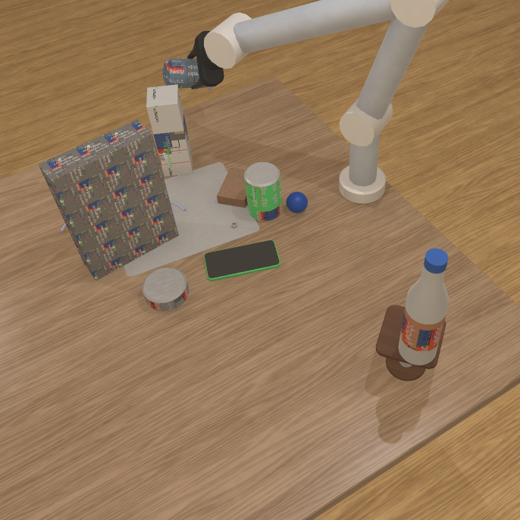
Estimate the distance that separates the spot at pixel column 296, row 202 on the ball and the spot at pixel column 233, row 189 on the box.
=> ~6 inches
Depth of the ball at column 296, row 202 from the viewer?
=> ~51 inches
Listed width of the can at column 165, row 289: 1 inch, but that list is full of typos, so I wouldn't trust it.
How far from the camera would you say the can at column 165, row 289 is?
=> ~46 inches
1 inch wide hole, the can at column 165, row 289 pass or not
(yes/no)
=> no
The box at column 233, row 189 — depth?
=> ~53 inches
